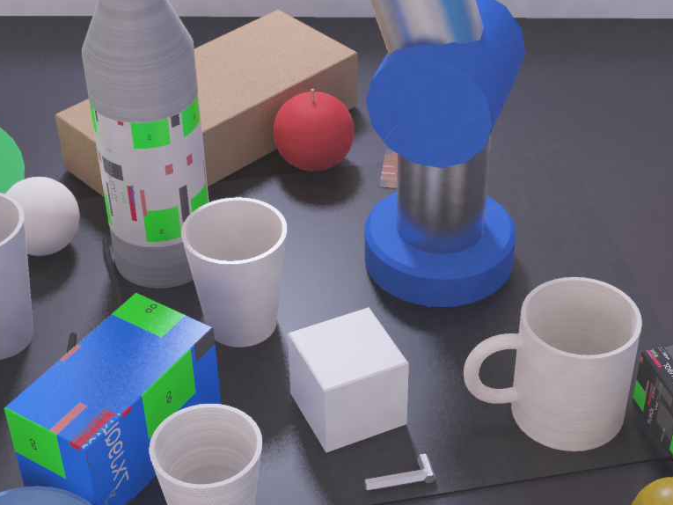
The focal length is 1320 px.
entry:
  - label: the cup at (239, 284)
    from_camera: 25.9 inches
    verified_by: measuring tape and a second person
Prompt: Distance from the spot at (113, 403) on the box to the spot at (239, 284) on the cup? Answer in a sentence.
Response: It comes to 4 inches.

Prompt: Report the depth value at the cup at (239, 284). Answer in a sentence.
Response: That's 25.9 inches.

